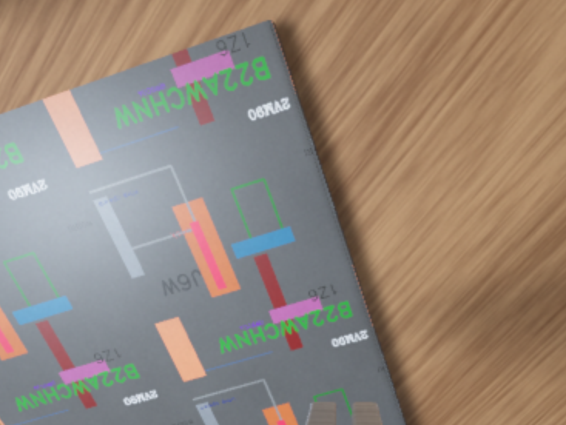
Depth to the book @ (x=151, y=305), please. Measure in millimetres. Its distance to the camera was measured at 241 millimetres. Depth: 241 millimetres.
